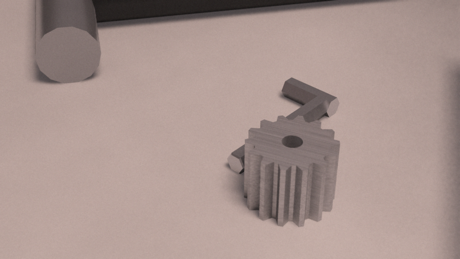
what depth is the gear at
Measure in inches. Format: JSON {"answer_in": 9.1}
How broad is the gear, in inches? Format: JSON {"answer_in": 1.2}
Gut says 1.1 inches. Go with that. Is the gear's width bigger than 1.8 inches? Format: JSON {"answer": false}
